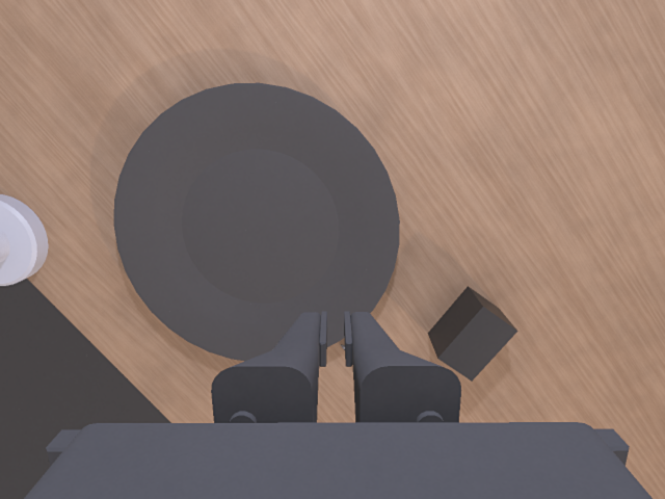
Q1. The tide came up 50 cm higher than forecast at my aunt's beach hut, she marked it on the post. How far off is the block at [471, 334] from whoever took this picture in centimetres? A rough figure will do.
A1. Approximately 41 cm

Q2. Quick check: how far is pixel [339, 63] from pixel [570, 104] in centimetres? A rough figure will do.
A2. Approximately 21 cm

